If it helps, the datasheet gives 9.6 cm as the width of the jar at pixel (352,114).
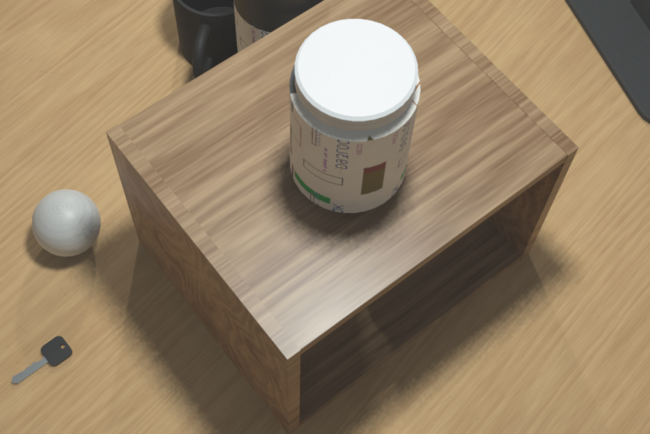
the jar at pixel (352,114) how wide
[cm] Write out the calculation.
Actual span ≈ 9.6 cm (from the question)
So the width is 9.6 cm.
